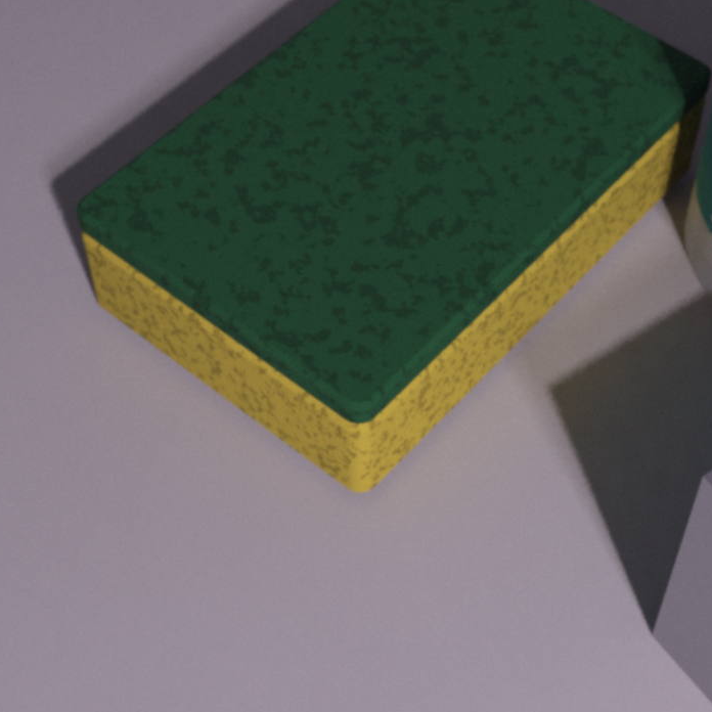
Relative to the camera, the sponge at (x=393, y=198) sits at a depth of 0.289 meters.
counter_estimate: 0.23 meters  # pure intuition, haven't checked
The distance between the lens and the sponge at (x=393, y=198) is 0.289 meters.
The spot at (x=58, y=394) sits 0.3 meters from the camera.
